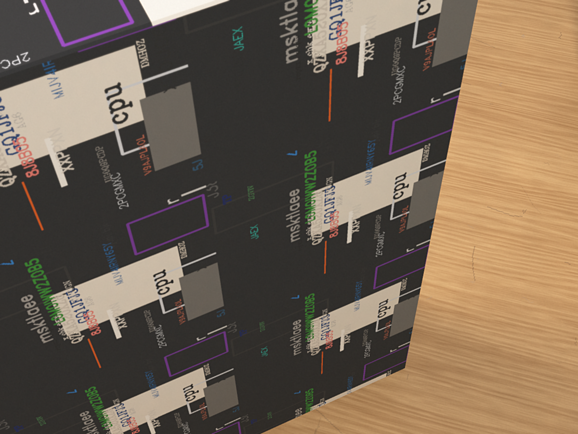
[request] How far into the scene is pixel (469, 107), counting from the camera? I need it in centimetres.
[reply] Around 61.3 centimeters.
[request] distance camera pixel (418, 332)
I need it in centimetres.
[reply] Around 52.3 centimeters.
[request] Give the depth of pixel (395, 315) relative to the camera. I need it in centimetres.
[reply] Around 45 centimeters.
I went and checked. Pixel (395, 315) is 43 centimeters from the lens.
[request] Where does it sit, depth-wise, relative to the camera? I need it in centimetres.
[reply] 43 centimeters.
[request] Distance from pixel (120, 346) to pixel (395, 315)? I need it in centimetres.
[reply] Around 13.9 centimeters.
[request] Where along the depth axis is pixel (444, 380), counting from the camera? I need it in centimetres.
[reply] Around 48.5 centimeters.
